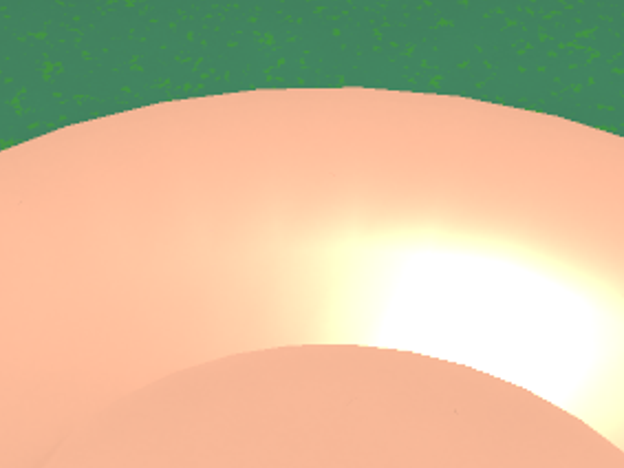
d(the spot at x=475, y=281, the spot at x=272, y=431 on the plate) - 3.7 cm
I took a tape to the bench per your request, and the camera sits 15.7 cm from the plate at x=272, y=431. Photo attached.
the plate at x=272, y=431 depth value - 15.7 cm
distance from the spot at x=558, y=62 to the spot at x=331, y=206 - 6.8 cm
